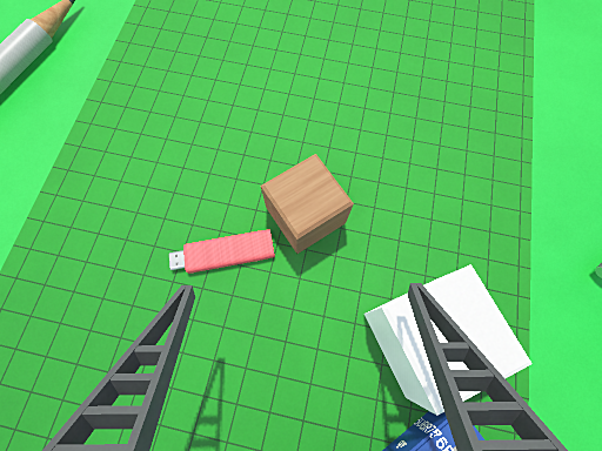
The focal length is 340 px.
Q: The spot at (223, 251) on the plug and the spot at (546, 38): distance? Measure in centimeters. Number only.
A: 22.2
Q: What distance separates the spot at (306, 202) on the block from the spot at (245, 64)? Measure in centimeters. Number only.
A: 10.4
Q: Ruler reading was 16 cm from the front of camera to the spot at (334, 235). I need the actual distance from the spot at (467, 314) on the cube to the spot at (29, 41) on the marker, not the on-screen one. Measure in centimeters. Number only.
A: 24.7
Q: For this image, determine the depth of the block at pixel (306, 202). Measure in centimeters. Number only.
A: 13.6
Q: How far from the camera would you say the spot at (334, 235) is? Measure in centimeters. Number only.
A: 16
